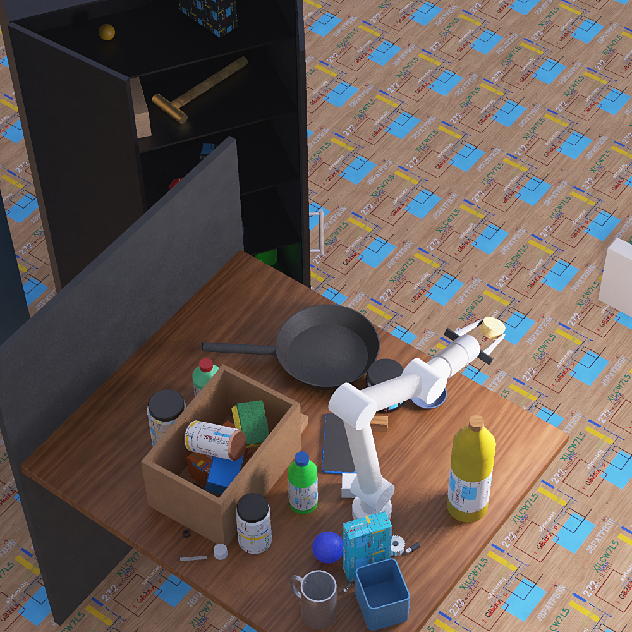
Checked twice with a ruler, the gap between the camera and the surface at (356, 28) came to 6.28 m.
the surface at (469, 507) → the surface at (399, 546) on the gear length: 0.19 m
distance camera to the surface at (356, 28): 6.28 m
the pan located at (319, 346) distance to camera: 4.28 m
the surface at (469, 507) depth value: 3.89 m
